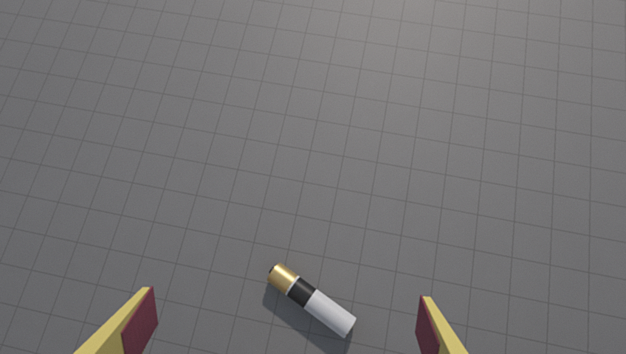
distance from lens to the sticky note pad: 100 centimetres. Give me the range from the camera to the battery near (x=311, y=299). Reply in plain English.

Roughly 18.1 centimetres.

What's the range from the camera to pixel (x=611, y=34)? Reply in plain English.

22.5 centimetres or so.

